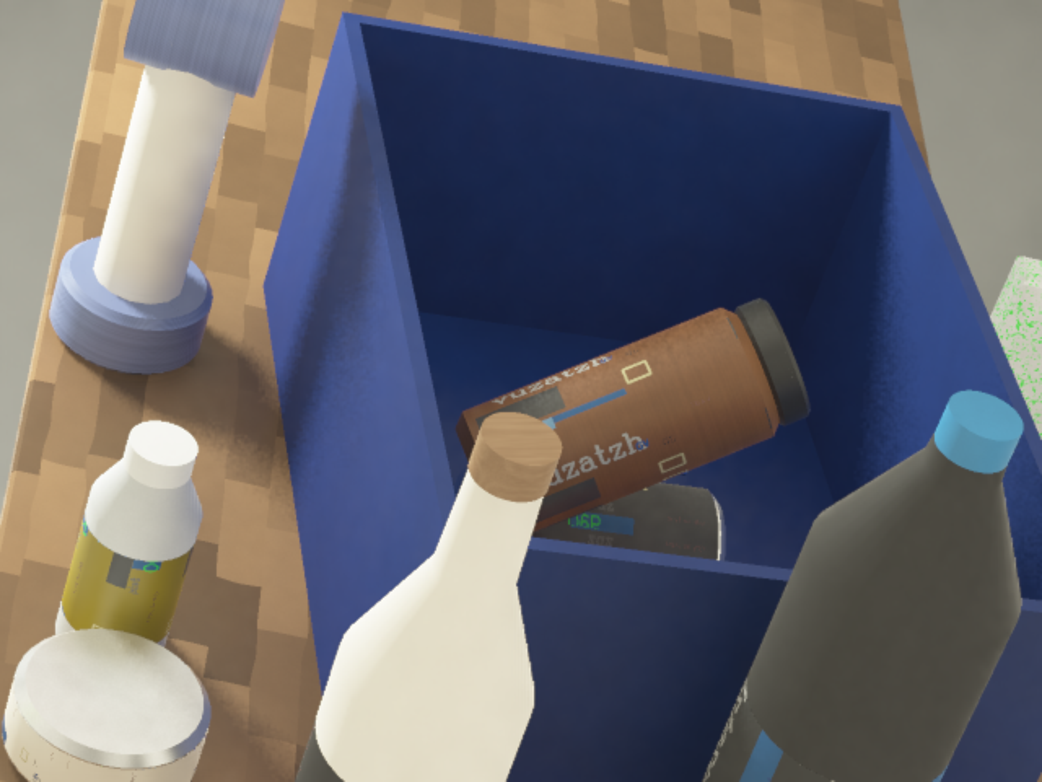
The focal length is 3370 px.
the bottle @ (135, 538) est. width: 0.05 meters
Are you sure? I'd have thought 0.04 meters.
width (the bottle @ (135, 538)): 0.05 meters
